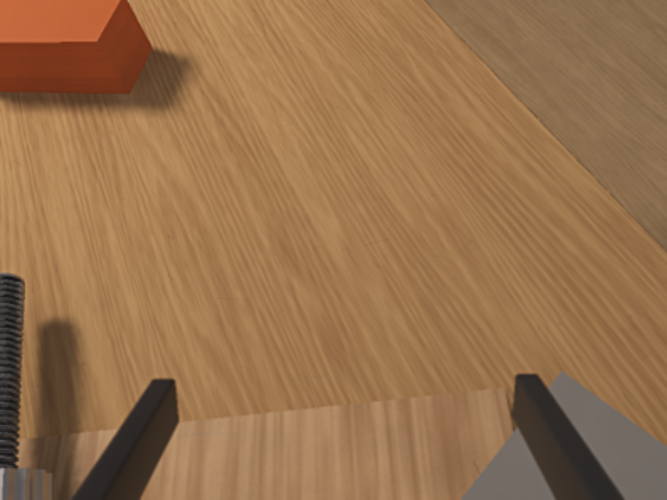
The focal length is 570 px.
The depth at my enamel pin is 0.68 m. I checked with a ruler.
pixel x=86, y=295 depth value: 0.259 m
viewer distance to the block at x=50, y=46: 0.305 m
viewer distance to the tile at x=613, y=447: 0.185 m
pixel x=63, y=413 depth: 0.231 m
